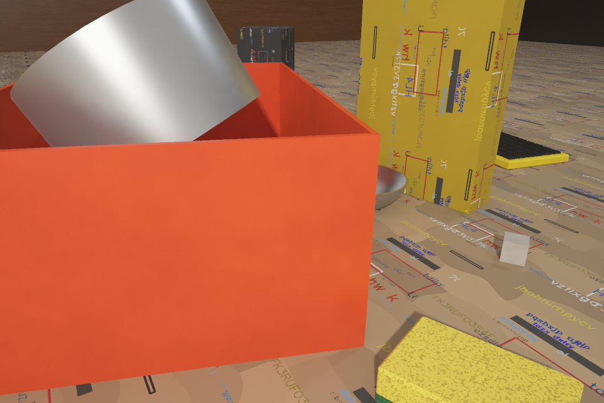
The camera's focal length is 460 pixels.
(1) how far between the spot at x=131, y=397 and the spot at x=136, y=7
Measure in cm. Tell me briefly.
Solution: Straight line: 26 cm.
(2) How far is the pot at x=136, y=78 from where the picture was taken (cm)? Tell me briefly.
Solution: Close to 30.1 cm.
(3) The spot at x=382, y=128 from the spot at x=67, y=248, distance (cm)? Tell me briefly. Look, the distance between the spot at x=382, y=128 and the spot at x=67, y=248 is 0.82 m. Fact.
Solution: 82 cm
